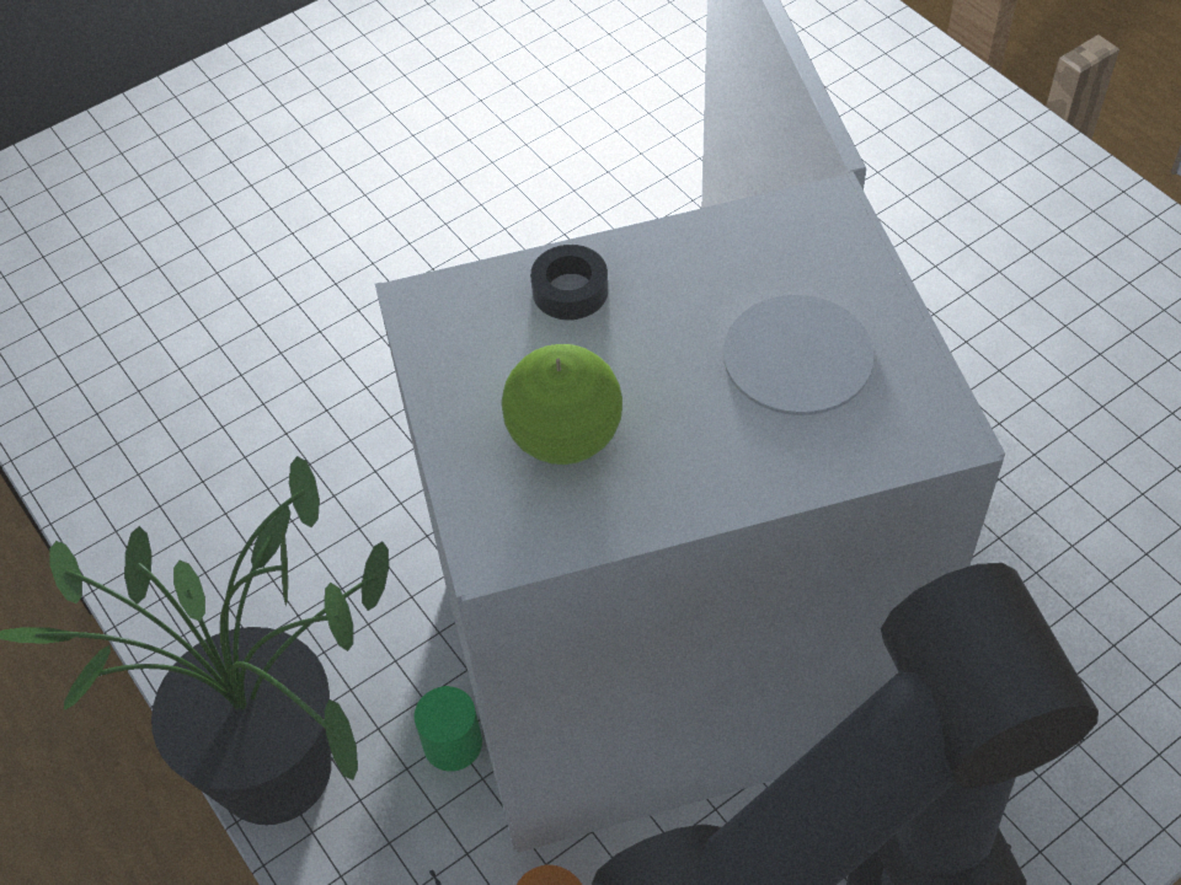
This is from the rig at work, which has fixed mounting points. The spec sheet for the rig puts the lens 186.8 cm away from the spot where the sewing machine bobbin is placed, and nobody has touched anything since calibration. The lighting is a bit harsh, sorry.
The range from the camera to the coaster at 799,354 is 102.9 cm.
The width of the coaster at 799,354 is 10 cm.
